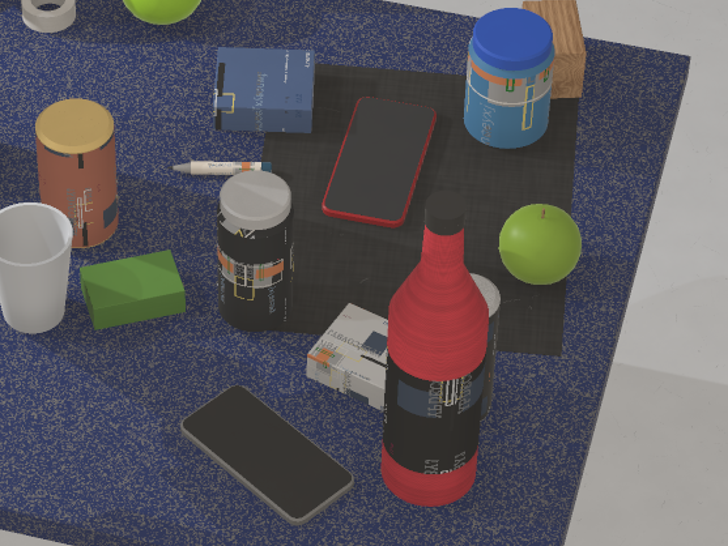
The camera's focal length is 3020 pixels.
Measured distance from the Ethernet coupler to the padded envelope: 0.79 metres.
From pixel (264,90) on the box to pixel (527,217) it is 0.29 metres.
